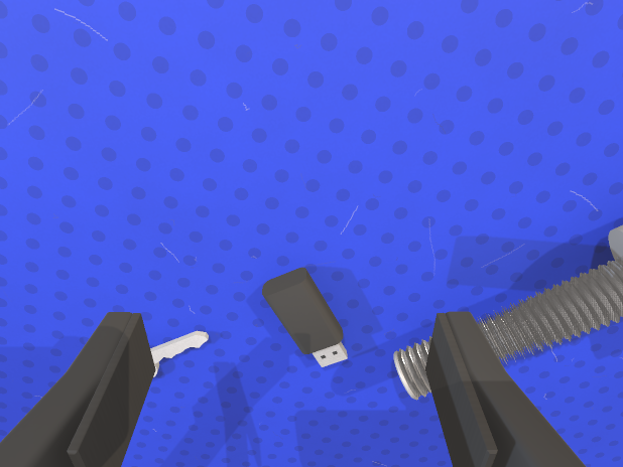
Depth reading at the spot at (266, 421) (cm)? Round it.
22cm
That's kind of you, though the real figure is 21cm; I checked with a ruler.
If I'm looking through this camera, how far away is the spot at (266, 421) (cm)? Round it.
21cm
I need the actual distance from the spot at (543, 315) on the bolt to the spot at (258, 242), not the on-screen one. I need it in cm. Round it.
10cm
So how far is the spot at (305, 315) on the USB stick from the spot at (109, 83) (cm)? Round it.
10cm
